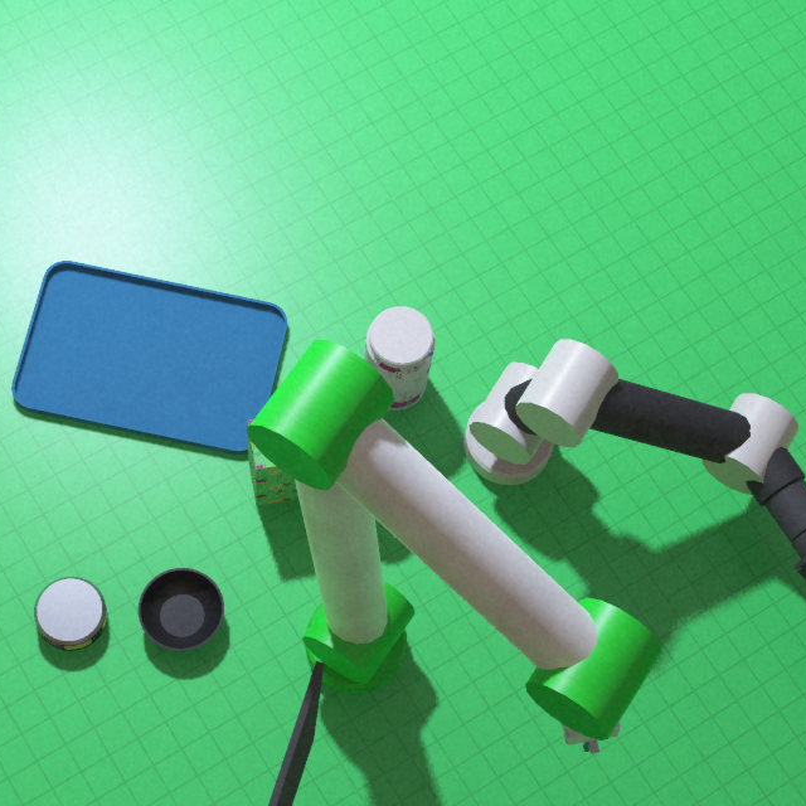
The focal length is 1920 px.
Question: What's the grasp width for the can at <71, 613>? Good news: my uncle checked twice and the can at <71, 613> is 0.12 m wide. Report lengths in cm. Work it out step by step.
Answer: Real size ≈ 12.0 cm (given)
So the width is 12.0 cm.
